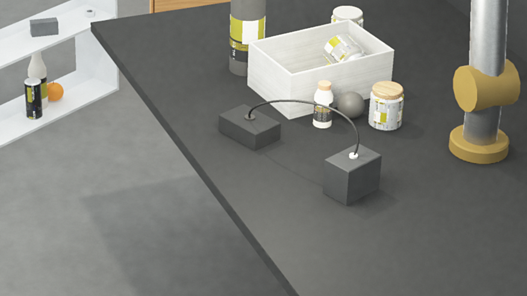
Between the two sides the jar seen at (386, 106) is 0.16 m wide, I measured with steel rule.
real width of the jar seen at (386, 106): 0.16 m.
